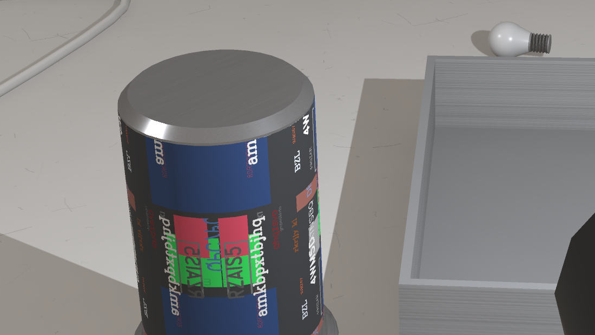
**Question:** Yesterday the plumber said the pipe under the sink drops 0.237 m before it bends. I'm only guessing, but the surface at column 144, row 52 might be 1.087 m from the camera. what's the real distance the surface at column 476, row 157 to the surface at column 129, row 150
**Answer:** about 0.289 m

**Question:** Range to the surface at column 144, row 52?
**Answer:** about 0.936 m

